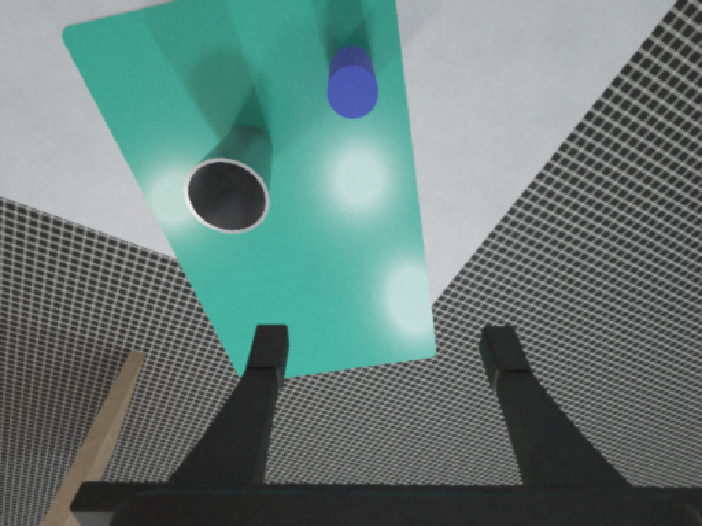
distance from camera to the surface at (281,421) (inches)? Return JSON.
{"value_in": 80.5}
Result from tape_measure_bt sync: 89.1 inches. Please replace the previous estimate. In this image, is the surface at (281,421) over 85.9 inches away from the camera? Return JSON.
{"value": true}
